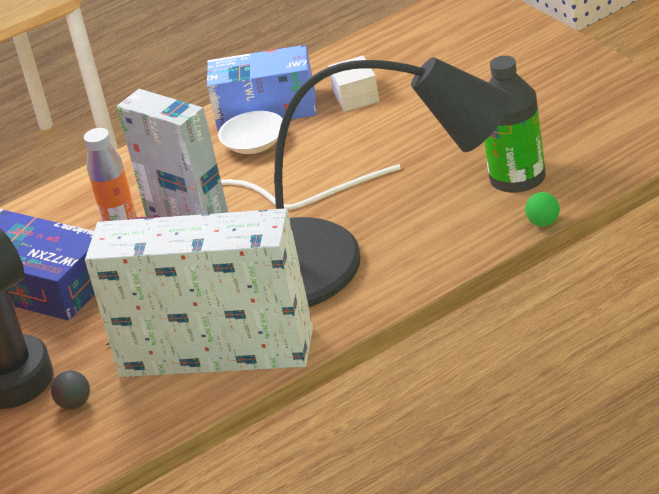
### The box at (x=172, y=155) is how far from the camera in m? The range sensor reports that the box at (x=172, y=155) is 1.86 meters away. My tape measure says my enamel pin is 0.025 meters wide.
1.86 meters

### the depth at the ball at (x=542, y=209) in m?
about 1.86 meters

